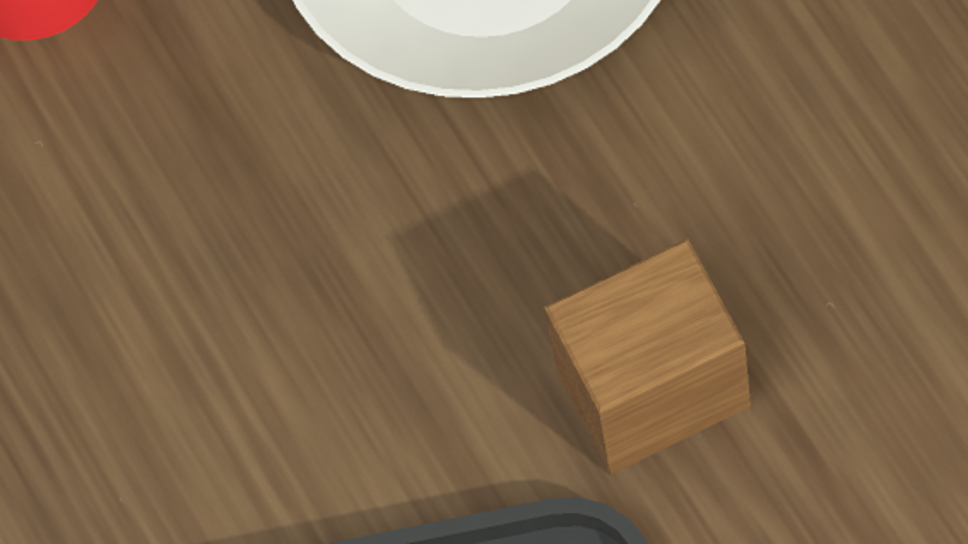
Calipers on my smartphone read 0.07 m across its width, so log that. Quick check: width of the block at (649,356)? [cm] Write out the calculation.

Depth: about 150.1 cm
Endpoints: (570, 394), (730, 316)
Apparent size = sqrt((730 - 570)^2 + (394 - 316)^2) = 178 px
Focal length: about 4270 px
Actual size = depth * apparent size / focal length = 150.1 * 178 / 4270 = 6.3 cm
